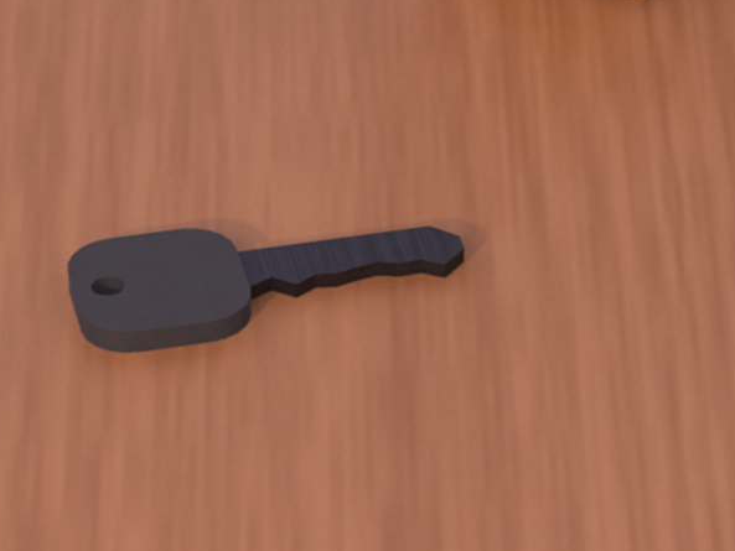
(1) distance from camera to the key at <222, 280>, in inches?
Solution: about 27.6 inches
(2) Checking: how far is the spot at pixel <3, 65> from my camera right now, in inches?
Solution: about 29.5 inches
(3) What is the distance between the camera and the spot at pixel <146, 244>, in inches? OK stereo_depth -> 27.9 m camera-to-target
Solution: It looks closer to 27.9 inches, so I'd double-check that 27.9 m.
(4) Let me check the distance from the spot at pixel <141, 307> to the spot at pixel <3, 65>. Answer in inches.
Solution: about 2.5 inches
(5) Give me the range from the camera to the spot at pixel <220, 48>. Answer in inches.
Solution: about 29.6 inches
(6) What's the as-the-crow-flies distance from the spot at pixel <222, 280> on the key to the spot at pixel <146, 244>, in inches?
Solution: about 0.5 inches
